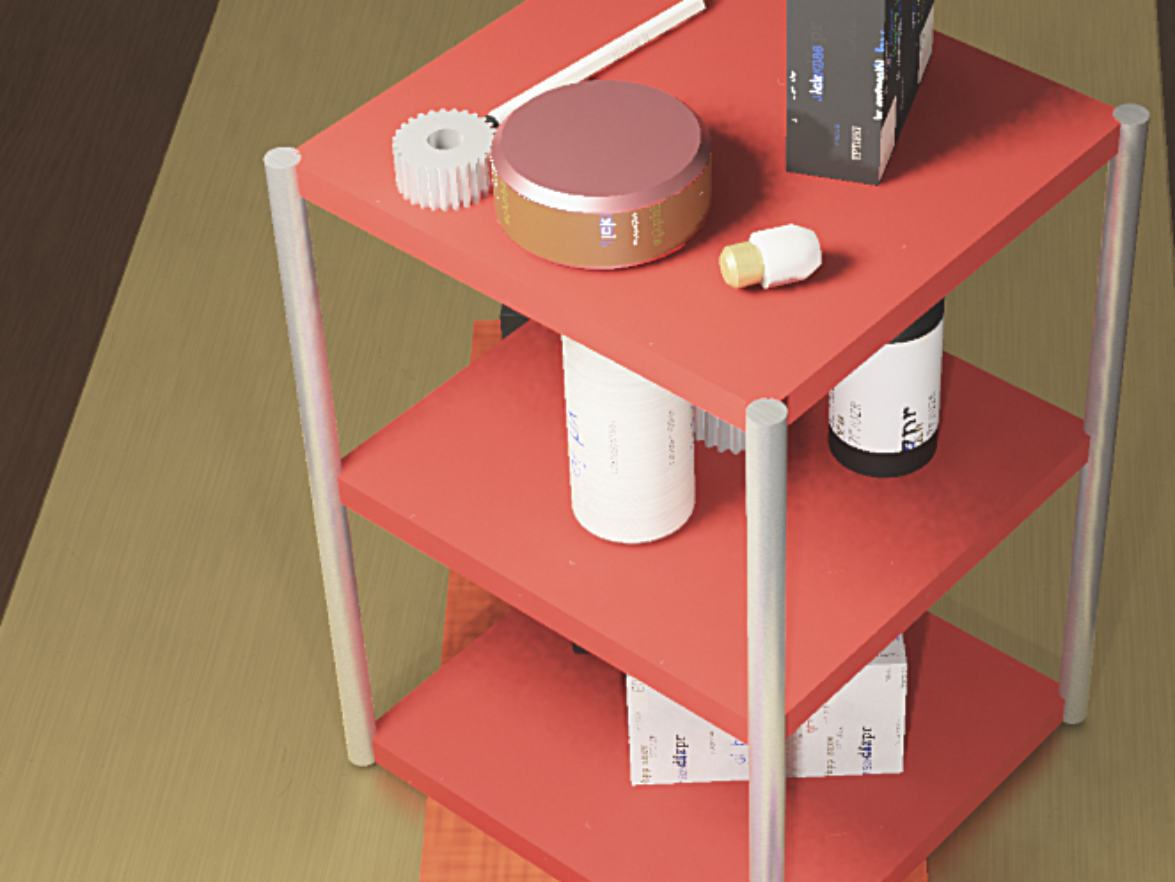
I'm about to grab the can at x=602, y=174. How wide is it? 0.083 m
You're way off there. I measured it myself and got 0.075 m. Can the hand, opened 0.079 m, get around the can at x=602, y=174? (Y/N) Y
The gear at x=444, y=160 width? 0.034 m
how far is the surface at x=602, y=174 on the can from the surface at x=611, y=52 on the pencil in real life 0.114 m
